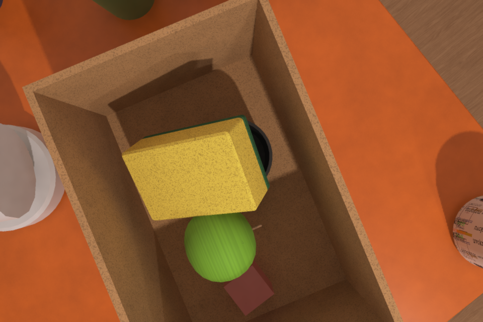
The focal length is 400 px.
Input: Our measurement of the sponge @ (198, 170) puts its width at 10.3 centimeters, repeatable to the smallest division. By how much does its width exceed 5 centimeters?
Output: 5.3 centimeters
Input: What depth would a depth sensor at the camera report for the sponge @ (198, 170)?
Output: 43.8 centimeters
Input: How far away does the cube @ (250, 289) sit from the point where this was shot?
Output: 56.3 centimeters
